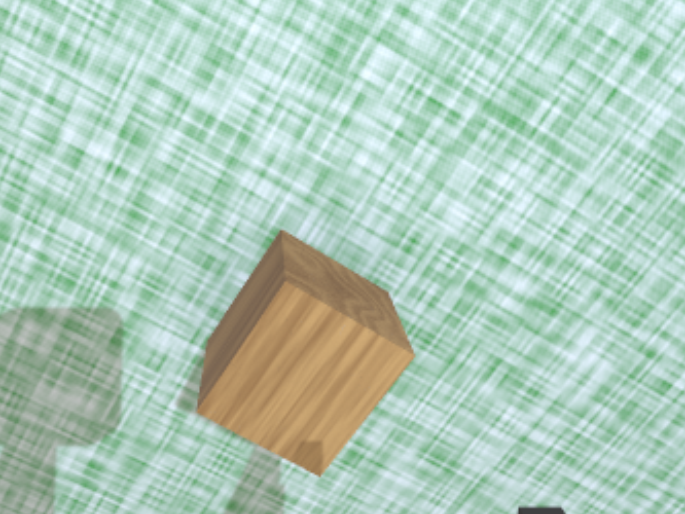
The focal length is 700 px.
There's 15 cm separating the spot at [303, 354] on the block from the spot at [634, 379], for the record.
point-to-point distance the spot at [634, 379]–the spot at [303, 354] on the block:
15 cm
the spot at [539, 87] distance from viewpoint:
25.1 cm
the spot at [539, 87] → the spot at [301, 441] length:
14.5 cm
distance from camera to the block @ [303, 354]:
22 cm
